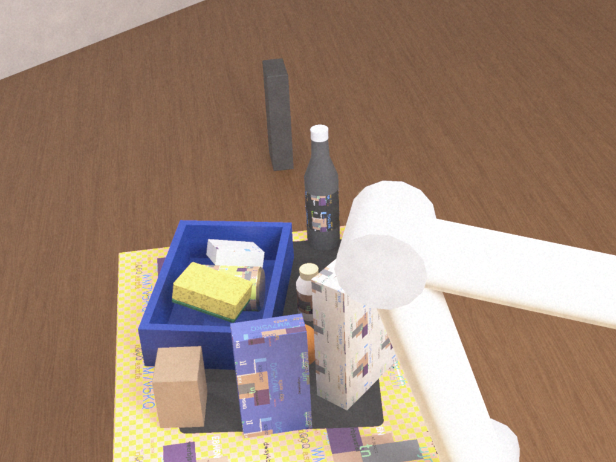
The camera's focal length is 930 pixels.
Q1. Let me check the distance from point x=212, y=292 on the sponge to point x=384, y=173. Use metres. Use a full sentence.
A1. The 3D distance between point x=212, y=292 on the sponge and point x=384, y=173 comes to 2.32m.

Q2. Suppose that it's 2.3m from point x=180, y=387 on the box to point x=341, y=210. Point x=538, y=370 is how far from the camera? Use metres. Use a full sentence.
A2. Along the camera's viewing axis, point x=538, y=370 is 2.82m out.

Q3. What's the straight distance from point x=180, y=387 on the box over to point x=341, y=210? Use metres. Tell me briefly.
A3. Straight-line distance, point x=180, y=387 on the box to point x=341, y=210: 2.3m.

